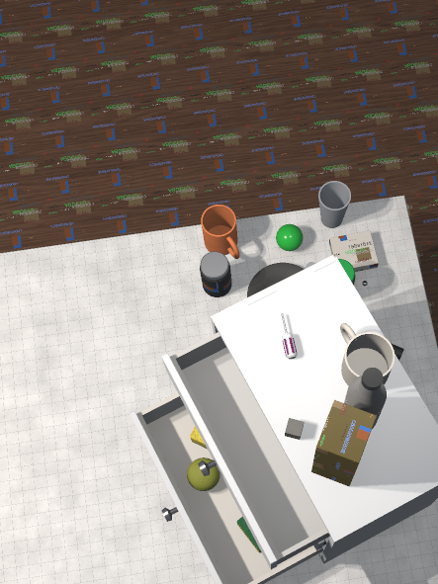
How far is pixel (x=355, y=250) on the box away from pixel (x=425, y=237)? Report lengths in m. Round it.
0.9 m.
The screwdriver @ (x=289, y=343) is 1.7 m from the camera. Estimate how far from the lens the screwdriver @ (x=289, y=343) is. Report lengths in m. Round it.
1.7 m.
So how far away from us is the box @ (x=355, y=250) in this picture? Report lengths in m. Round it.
2.1 m.
